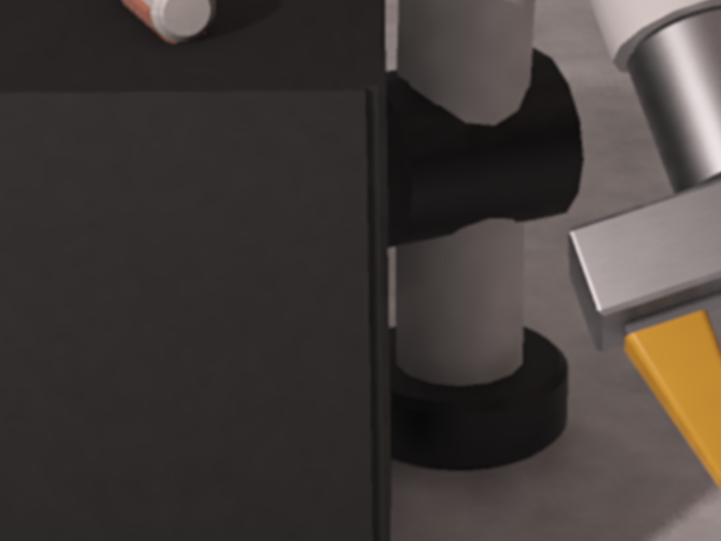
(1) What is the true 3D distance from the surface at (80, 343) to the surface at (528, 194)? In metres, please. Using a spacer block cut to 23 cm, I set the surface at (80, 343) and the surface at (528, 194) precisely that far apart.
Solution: 0.23 m
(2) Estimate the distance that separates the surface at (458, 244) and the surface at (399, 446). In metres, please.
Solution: 0.076 m
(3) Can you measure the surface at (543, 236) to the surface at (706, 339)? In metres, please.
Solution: 0.398 m
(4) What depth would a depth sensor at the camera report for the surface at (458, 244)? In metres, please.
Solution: 0.842 m
